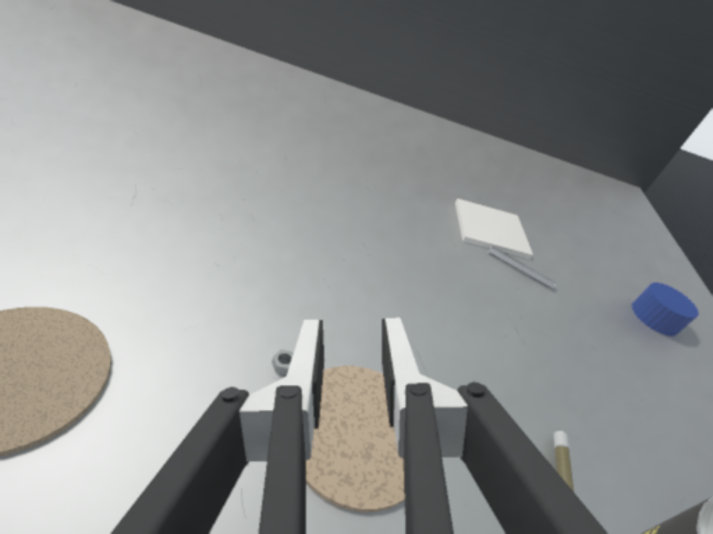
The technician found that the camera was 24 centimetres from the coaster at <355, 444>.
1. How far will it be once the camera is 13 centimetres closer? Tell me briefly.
That would be 11 centimetres.
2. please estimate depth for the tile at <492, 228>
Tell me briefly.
The depth is 45.8 centimetres.
